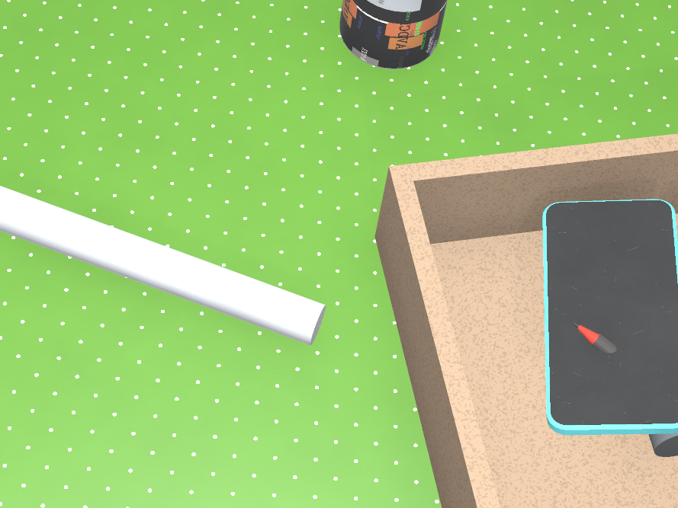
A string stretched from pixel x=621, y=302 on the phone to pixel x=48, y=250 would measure 34cm.
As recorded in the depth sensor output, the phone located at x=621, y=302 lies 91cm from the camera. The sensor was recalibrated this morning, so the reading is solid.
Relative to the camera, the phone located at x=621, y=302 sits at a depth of 91cm.
